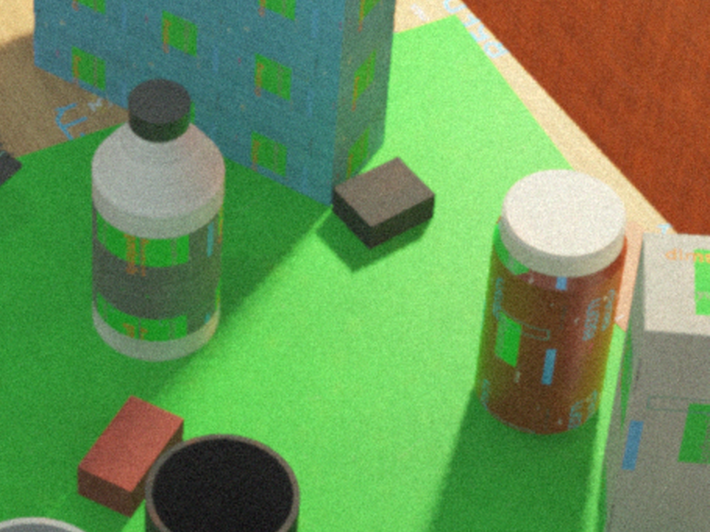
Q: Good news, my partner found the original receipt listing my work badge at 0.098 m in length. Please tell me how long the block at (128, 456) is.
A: 0.06 m.
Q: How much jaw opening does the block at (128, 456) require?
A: 0.03 m.
